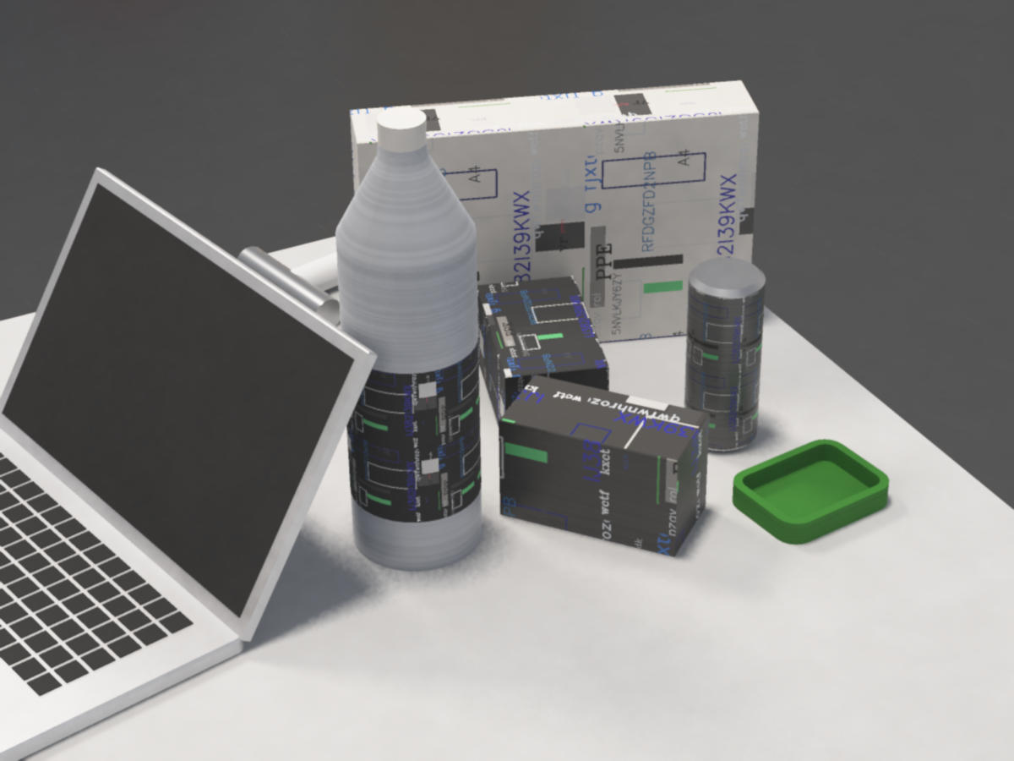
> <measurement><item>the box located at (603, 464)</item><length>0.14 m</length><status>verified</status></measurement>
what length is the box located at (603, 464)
0.14 m
